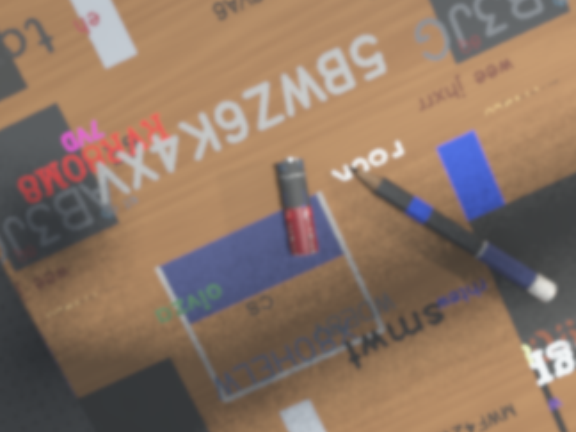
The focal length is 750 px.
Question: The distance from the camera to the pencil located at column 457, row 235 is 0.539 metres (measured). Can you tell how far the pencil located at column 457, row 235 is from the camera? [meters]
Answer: That's 0.539 metres.

